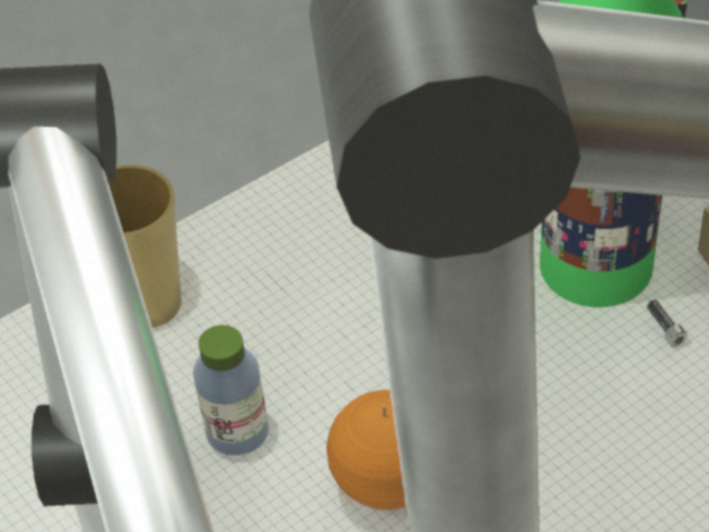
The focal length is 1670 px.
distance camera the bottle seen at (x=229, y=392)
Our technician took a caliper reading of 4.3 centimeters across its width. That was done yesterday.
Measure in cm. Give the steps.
Real span = 4.3 cm (given)
Opposite edges: (198, 396), (261, 383)
Span in pixels = √((261 − 198)² + (396 − 383)²) = 64 px
Distance = focal length × real span / span in pixels = 1670 × 4.3 / 64 = 112.2 cm
